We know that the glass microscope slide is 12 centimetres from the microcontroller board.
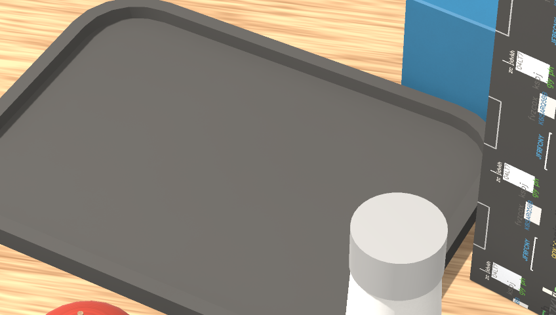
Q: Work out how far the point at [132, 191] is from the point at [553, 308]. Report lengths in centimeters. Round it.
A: 21 centimetres.
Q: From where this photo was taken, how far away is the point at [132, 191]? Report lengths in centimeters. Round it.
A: 90 centimetres.
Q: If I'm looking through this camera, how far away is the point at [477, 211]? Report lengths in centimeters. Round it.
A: 82 centimetres.
